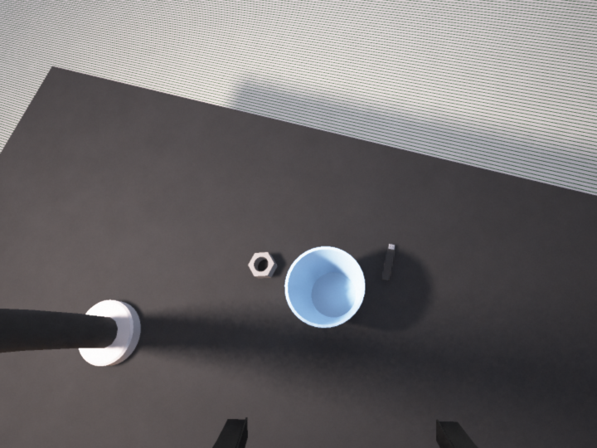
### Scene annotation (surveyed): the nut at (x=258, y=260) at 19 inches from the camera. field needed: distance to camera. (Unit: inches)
No need to estimate: it's 19 inches.

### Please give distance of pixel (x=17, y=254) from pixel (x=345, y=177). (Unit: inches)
It comes to 19.1 inches.

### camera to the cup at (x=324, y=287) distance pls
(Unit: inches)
Depth: 18 inches.

